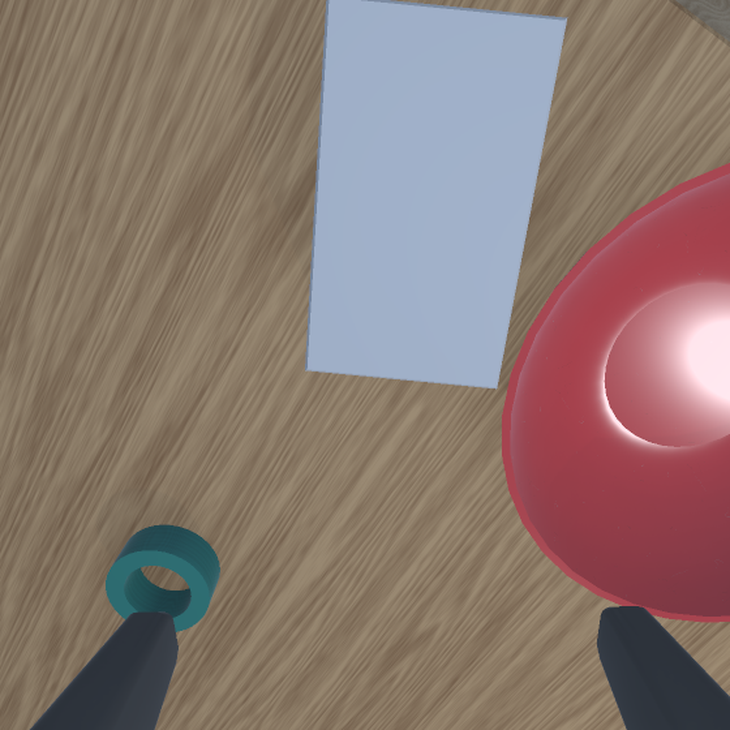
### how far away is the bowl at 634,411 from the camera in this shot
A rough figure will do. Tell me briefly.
Seen from the camera, the bowl at 634,411 lies at a depth of 25 centimeters.

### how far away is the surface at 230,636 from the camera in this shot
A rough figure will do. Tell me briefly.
The camera is separated from the surface at 230,636 by 31 centimeters.

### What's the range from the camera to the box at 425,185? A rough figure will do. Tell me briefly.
The camera sees the box at 425,185 at a depth of 17 centimeters.

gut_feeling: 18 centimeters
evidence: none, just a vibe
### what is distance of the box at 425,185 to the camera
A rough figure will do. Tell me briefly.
The depth of the box at 425,185 is 17 centimeters.

